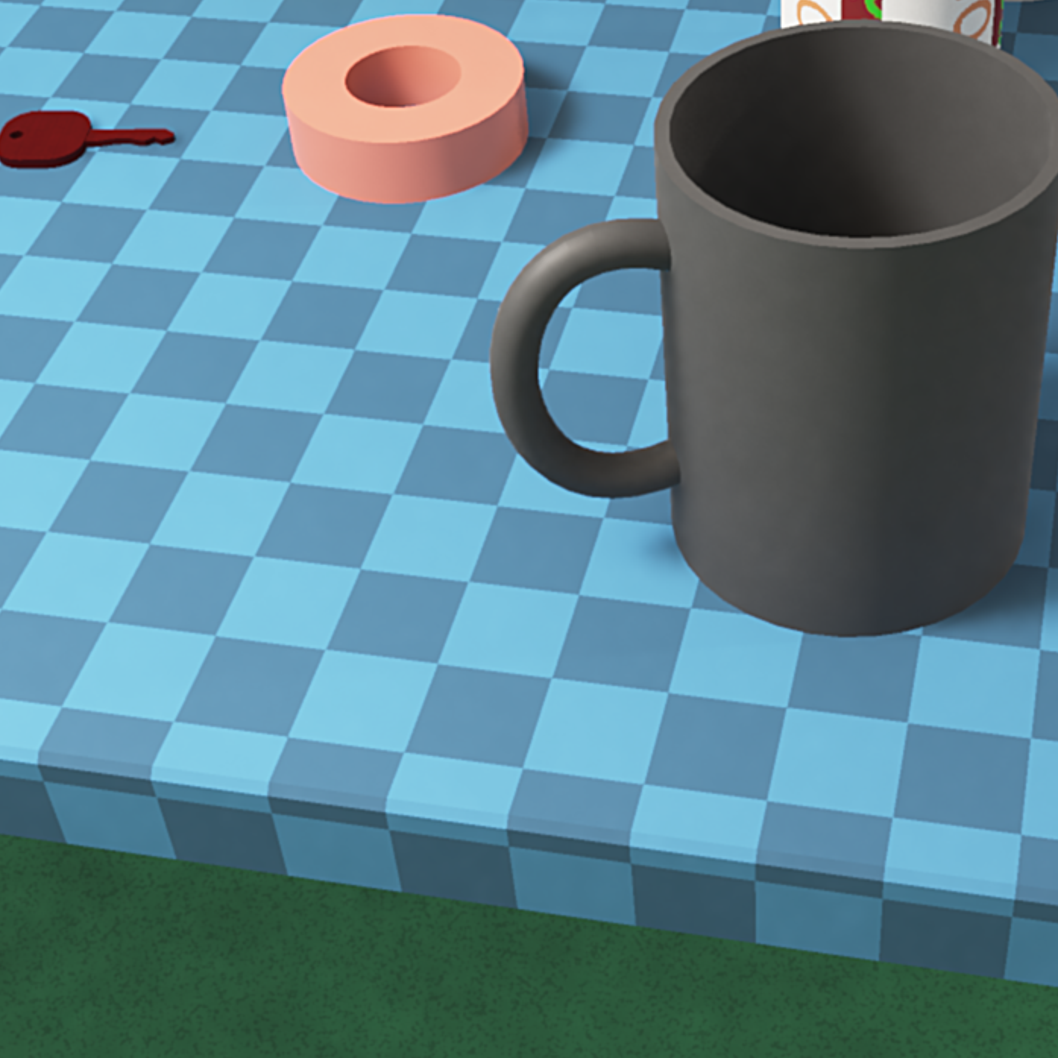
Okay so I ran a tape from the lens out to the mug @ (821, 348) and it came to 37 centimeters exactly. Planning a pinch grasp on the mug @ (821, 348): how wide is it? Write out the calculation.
Distance ≈ 37.0 cm (as stated)
Endpoints: (509, 288), (1044, 349)
Apparent size = √((1044 − 509)² + (349 − 288)²) = 538 px
Focal length ≈ 2090 px
Physical size = distance × apparent size / focal length = 37.0 × 538 / 2090 = 9.5 cm
